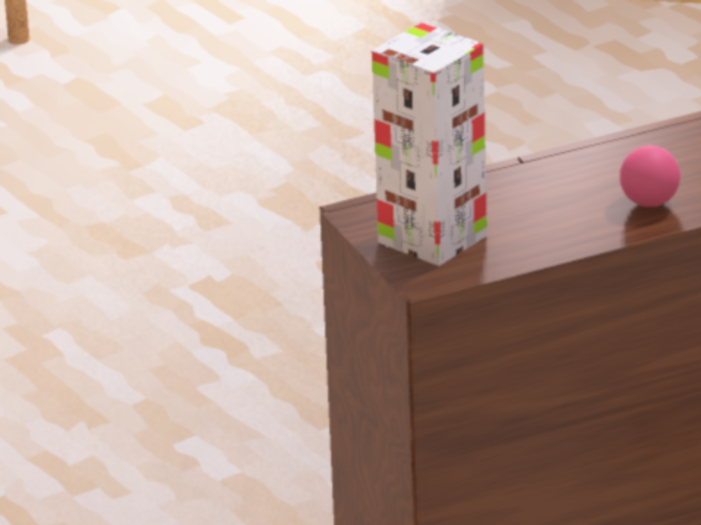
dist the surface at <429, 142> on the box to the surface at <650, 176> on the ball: 0.23 m
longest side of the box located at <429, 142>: 0.22 m
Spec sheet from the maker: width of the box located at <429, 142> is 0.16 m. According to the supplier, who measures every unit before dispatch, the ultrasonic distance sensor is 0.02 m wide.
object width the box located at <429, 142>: 0.16 m
